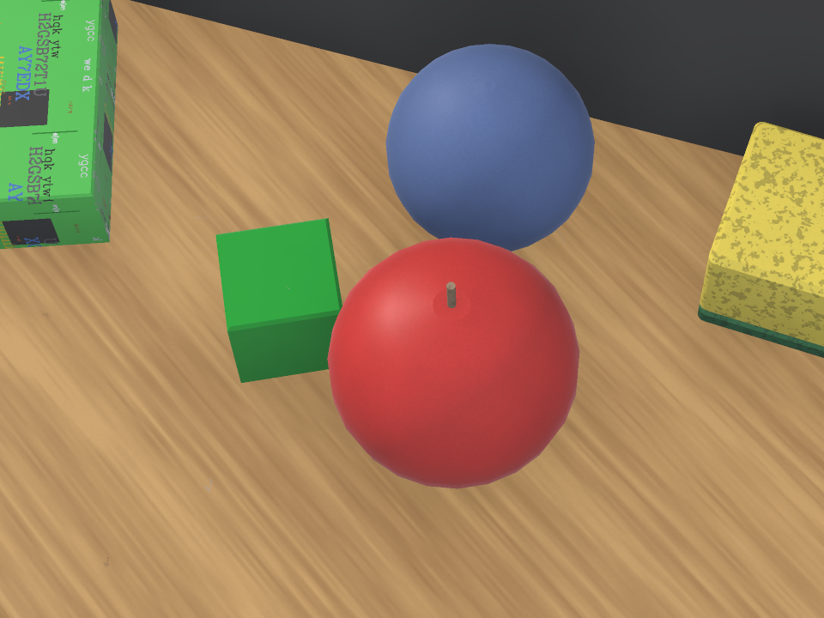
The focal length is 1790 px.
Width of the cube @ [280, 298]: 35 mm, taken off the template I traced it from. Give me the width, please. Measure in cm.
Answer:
3.5 centimeters
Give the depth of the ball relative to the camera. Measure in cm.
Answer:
Roughly 53.9 centimeters
